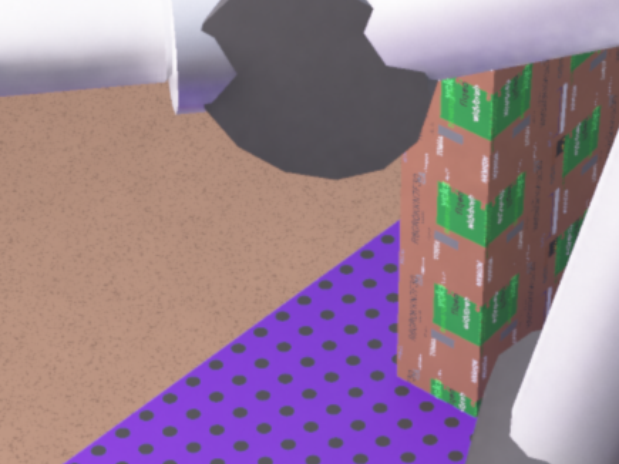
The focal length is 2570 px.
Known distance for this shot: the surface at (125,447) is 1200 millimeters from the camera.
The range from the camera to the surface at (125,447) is 1200 millimeters.
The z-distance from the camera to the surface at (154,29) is 896 millimeters.
